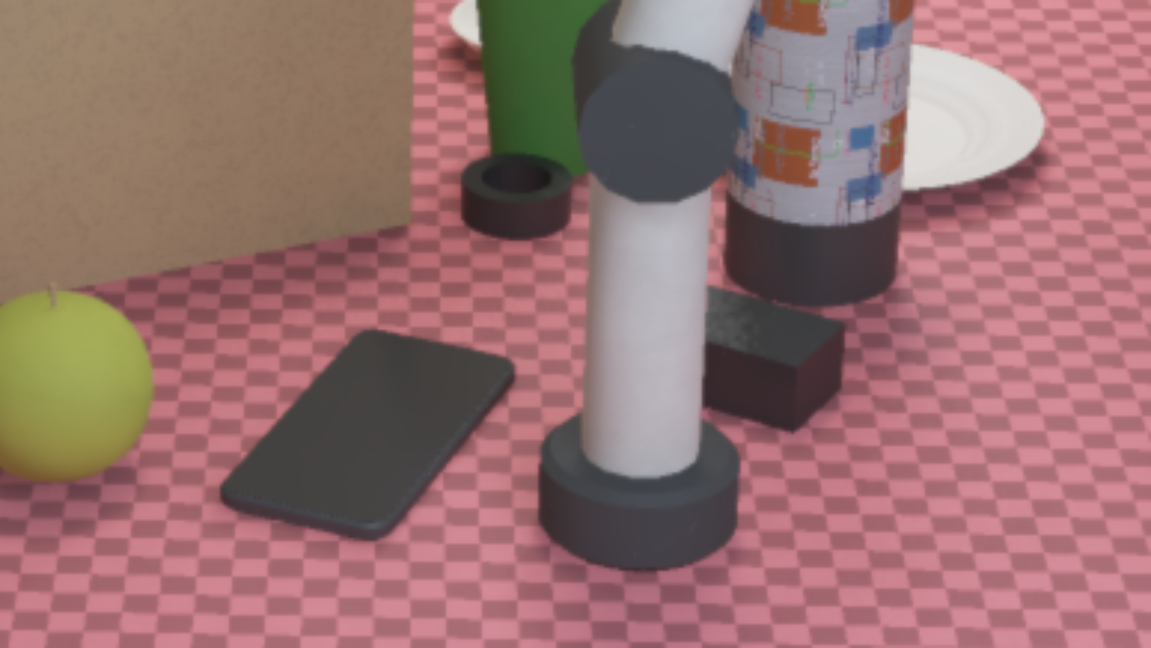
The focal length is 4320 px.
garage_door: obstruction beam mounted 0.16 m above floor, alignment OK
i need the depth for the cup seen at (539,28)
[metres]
1.95 meters

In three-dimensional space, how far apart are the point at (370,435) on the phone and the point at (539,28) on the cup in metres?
0.27 meters

